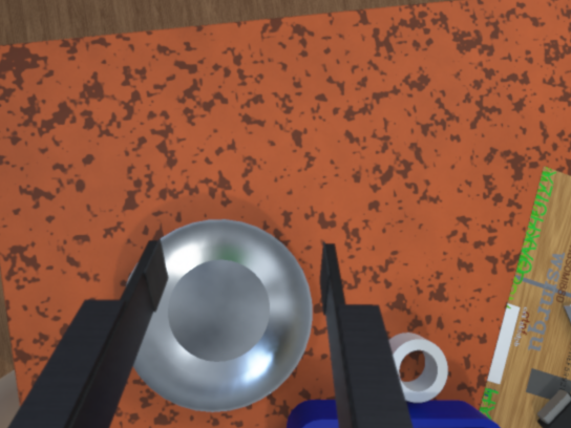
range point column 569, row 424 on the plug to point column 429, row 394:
130 millimetres
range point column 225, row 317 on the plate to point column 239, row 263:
43 millimetres
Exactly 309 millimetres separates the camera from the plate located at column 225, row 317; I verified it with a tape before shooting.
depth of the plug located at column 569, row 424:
338 millimetres
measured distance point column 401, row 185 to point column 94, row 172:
269 millimetres
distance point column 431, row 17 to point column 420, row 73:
57 millimetres
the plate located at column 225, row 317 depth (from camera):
309 millimetres
